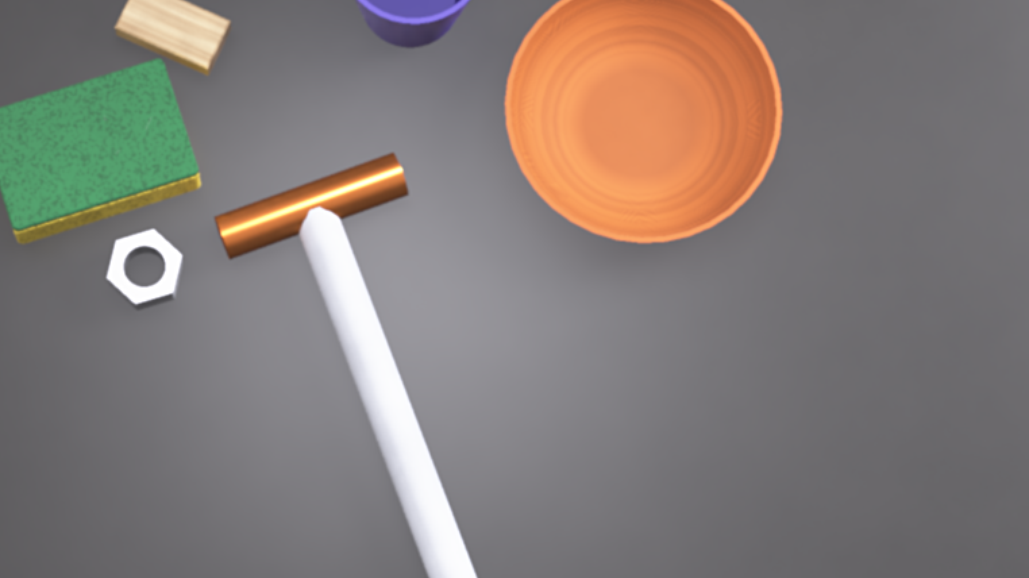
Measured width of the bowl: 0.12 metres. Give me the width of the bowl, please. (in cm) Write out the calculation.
True span: about 12.0 cm (your figure)
Answer: 12.0 cm
